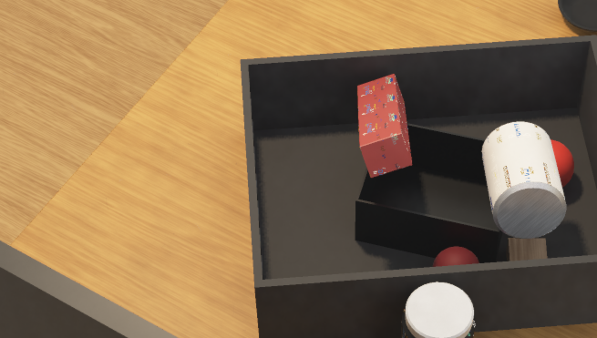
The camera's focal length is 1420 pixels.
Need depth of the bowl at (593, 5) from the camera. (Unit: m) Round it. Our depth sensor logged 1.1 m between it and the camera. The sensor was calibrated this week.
1.1
